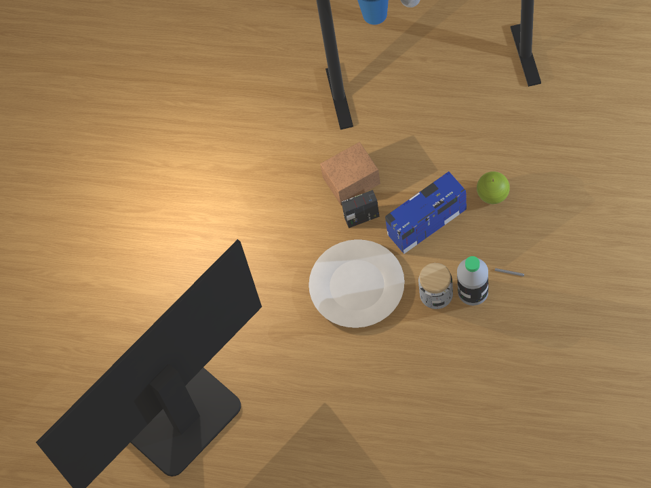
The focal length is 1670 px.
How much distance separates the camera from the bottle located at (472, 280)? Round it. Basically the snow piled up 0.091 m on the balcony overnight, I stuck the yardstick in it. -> ~3.5 m
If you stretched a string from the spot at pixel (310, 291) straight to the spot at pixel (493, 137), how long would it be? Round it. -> ~0.5 m
